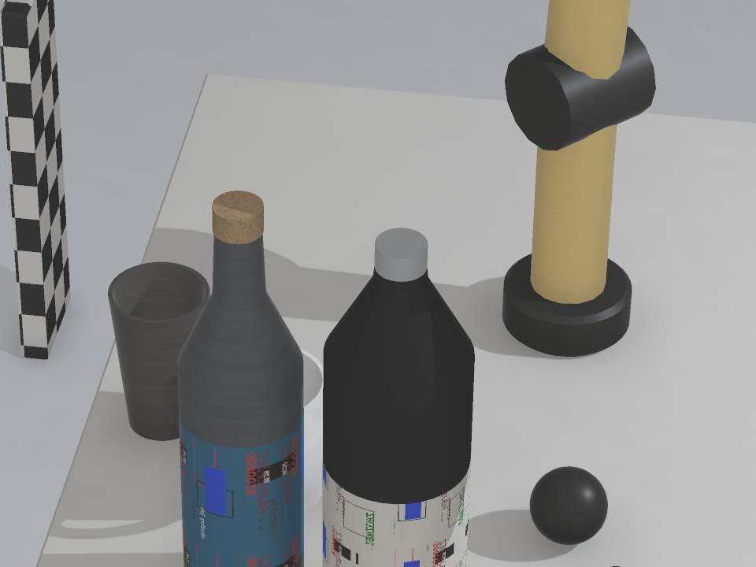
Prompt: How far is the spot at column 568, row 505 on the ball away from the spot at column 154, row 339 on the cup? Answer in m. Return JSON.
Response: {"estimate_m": 0.29}

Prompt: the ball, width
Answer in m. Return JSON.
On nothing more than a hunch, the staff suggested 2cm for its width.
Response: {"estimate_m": 0.05}

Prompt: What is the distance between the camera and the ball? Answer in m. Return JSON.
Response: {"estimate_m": 2}

